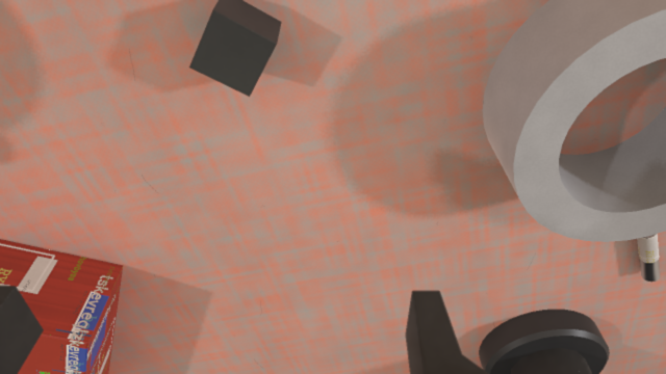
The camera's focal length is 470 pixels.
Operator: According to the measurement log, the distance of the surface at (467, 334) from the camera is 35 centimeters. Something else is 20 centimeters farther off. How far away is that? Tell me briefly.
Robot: Going by the figure you gave, it's 55 centimeters.
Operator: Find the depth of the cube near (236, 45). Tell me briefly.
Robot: 18.5 centimeters from the camera.
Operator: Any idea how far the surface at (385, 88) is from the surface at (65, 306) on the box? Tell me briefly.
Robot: It comes to 21.4 centimeters.
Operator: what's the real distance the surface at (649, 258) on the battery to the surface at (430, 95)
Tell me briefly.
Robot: 18.2 centimeters
